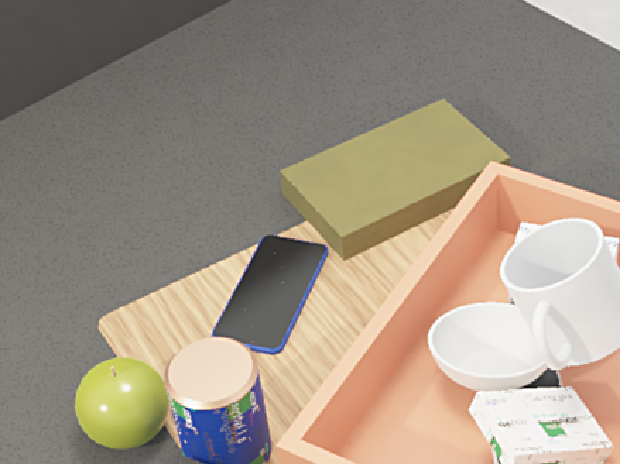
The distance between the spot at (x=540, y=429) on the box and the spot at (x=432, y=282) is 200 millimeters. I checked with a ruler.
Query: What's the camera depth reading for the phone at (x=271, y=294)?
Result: 1282 millimeters
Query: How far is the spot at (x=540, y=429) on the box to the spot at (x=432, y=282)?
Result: 200 millimeters
